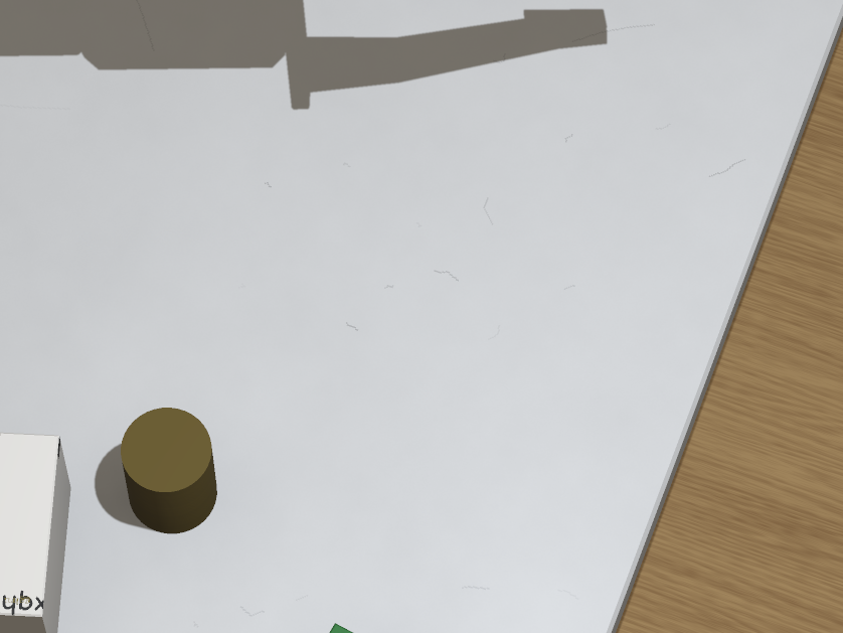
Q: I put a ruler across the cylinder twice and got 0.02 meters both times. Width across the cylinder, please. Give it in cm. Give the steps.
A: Physical size = 2.0 cm (as stated)
There's nothing to calculate: the width is 2.0 cm.
